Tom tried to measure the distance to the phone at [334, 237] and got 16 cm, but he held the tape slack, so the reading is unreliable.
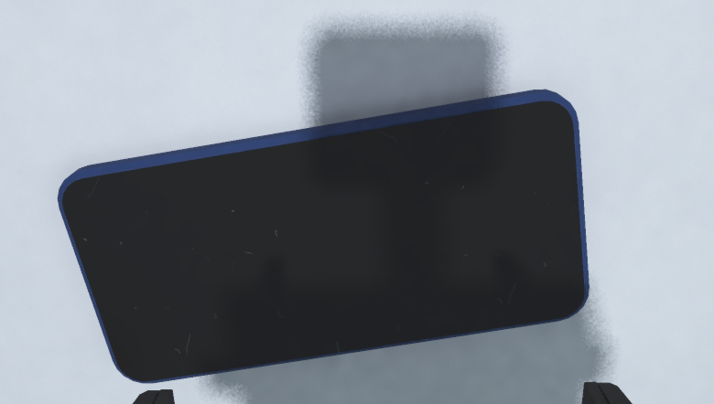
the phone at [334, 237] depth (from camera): 19.5 cm
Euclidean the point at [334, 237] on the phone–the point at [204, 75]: 5.9 cm
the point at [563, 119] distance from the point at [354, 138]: 5.8 cm
